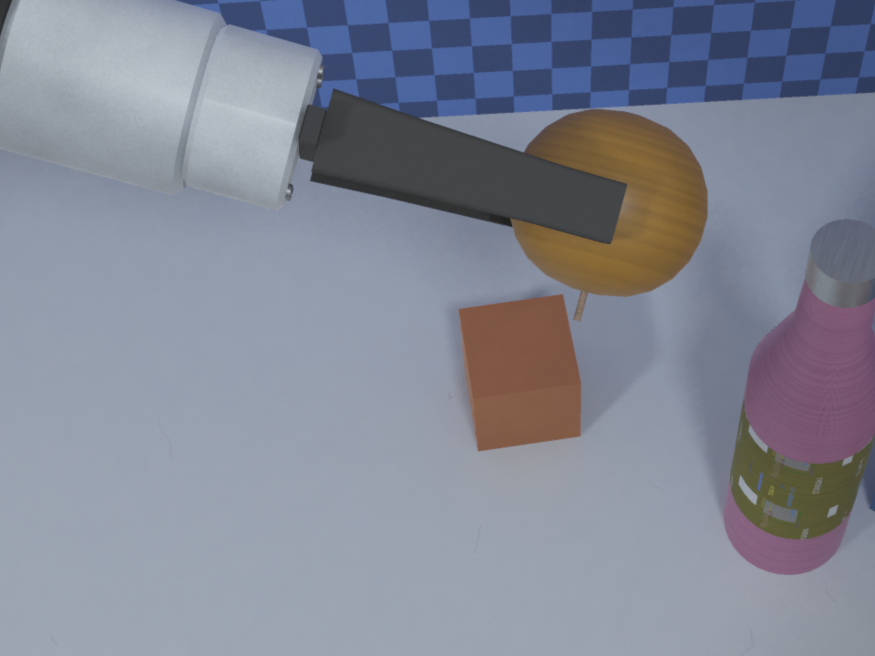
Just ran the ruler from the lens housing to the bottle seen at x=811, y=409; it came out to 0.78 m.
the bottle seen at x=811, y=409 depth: 0.78 m
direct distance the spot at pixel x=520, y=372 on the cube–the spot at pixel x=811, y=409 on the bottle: 0.197 m
